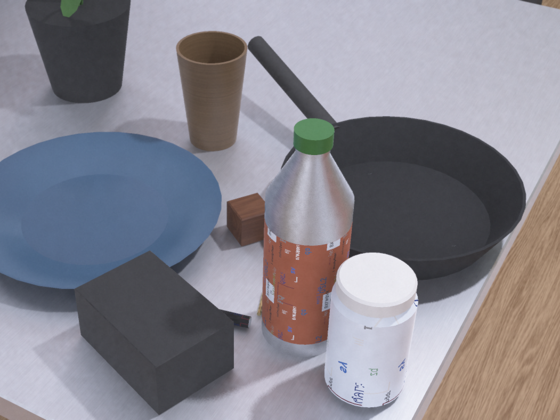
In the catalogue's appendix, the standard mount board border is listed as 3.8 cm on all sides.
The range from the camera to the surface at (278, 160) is 100.9 cm.
